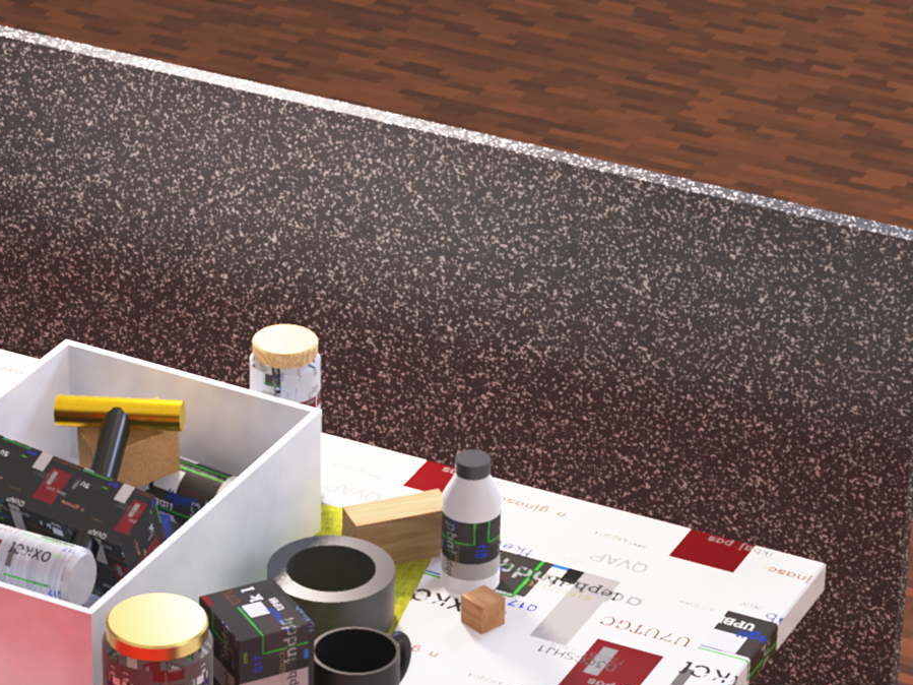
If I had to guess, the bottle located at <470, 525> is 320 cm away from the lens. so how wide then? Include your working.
Distance ≈ 358.7 cm
Edge pixels: (442, 521), (500, 522)
Span in pixels = √((500 - 442)² + (522 - 521)²) = 58 px
Focal length ≈ 4220 px
Actual span = distance × span in pixels / focal length = 358.7 × 58 / 4220 = 4.9 cm
